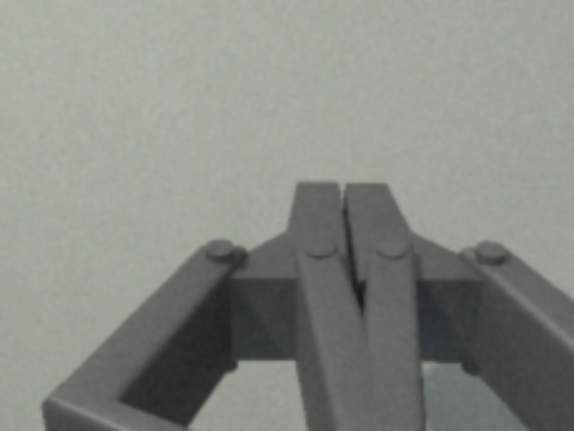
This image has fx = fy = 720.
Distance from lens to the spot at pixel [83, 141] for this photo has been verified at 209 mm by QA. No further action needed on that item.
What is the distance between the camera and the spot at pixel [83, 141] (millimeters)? 209
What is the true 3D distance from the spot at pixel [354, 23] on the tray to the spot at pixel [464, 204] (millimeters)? 62
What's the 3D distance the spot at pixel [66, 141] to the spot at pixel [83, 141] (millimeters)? 5
